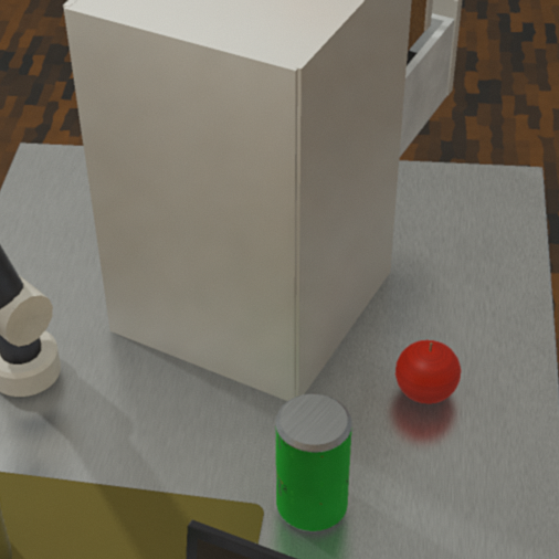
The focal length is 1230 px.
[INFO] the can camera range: 1053 mm
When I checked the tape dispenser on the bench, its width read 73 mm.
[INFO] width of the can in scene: 63 mm
